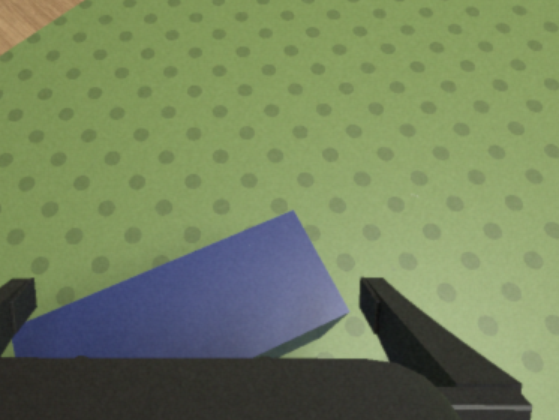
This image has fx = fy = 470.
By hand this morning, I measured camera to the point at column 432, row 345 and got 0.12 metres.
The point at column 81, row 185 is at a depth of 0.304 metres.
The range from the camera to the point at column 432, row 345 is 0.12 metres.
